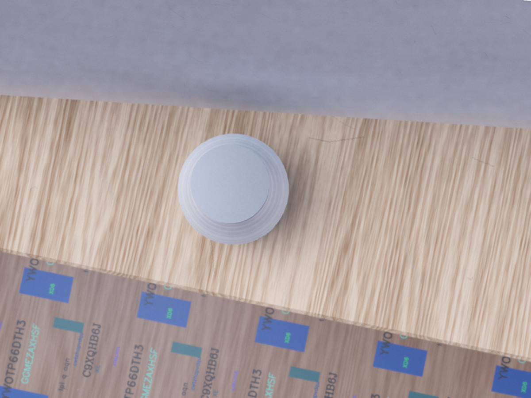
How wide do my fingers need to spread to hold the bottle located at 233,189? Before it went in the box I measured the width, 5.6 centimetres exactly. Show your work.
True span ≈ 5.6 cm (as stated)
Answer: 5.6 cm
